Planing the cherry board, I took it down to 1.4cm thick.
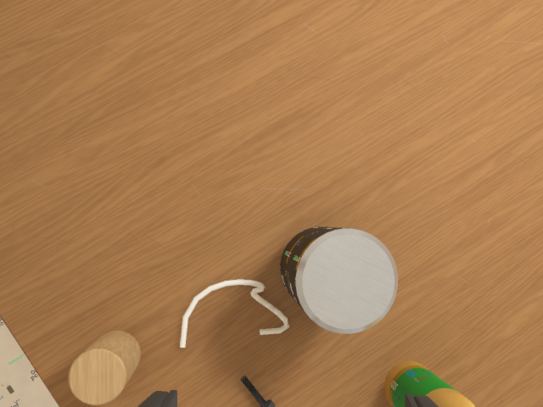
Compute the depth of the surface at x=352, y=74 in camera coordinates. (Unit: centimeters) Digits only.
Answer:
45.2
